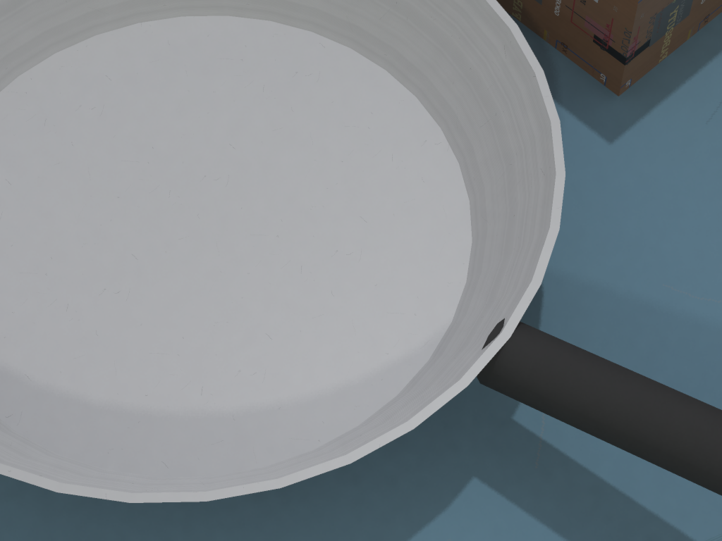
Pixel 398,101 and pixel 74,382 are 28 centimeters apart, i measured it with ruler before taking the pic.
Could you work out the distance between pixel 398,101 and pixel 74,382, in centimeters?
28 centimeters.
